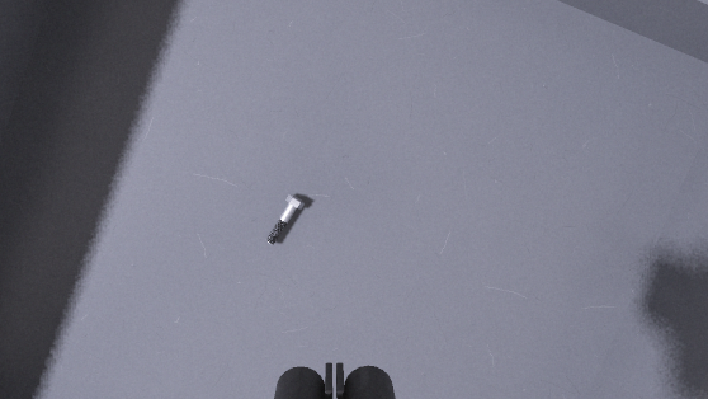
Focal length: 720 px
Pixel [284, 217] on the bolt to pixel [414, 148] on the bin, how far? 58 mm.
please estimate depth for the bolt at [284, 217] 284 mm.
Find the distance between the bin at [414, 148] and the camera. 288 mm.
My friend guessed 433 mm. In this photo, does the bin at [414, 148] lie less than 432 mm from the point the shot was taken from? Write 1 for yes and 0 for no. 1
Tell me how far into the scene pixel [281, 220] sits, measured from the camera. 285 mm.
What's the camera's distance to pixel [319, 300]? 295 mm.
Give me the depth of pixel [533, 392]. 305 mm.
